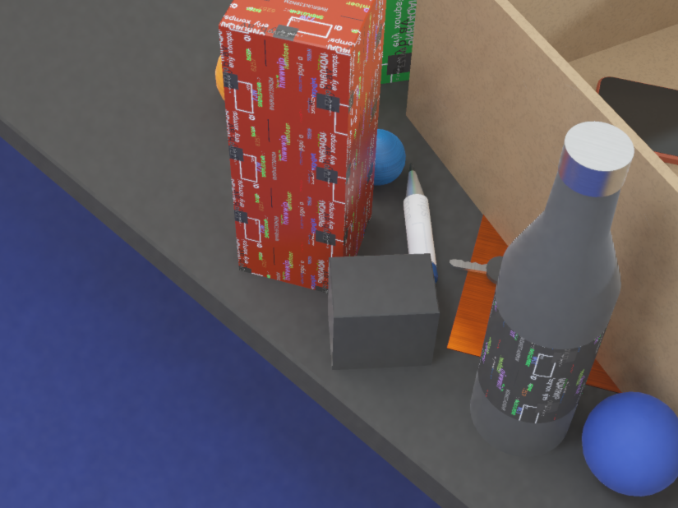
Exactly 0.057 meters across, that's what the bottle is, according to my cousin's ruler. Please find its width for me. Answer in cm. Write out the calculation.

Actual span = 5.7 cm (as stated)
So the width is 5.7 cm.
